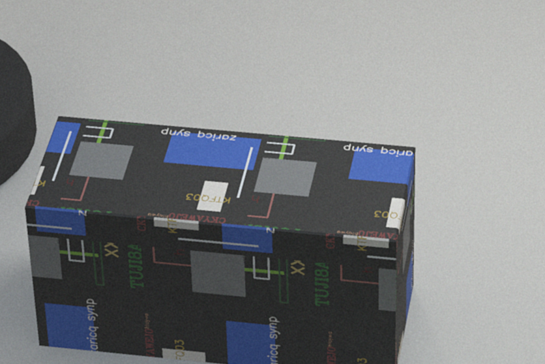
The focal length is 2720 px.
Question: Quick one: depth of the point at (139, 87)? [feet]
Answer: 4.8

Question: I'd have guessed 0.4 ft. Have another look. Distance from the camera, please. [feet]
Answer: 4.8

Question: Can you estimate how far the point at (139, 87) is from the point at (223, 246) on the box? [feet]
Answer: 0.8

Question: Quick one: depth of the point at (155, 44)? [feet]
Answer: 4.9

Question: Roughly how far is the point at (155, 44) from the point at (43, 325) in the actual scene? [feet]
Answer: 0.8

